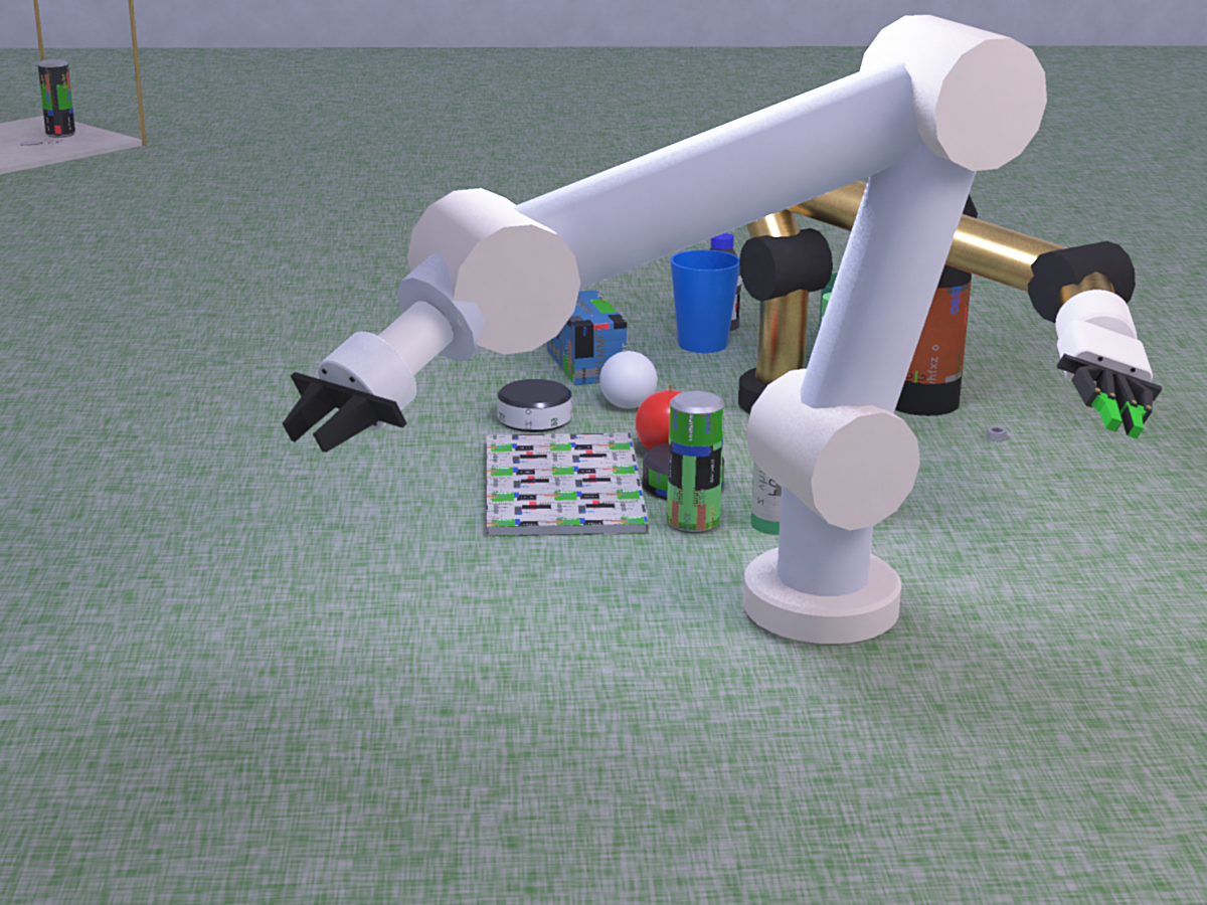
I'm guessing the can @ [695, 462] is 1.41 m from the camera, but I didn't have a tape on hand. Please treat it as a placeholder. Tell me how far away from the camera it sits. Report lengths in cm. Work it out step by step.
Real size ~ 5.1 cm
Edge pixels: (669, 461), (721, 462)
Size in pixels = sqrt((721 - 669)**2 + (462 - 461)**2) = 52 px
Focal length ~ 1770 px
Distance from the camera = focal length * real size / size in pixels = 1770 * 5.1 / 52 = 173.6 cm
